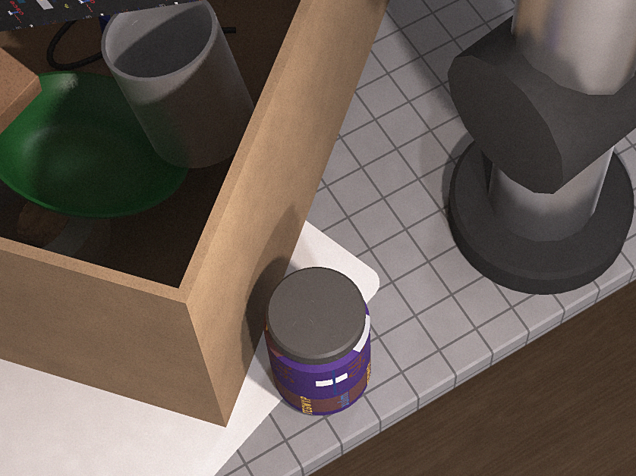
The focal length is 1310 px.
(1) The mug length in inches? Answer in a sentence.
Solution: The true length of the mug, not its pixel size, is 4.8 inches.
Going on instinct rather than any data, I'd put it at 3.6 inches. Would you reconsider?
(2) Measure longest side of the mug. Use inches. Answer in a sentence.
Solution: The span of the mug along its longest direction is 4.8 inches.
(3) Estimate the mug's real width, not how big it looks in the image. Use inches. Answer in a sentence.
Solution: Width-wise, the mug comes in at 3.1 inches.
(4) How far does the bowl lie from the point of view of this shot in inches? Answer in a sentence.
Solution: The z-distance from the camera to the bowl is 38.8 inches.
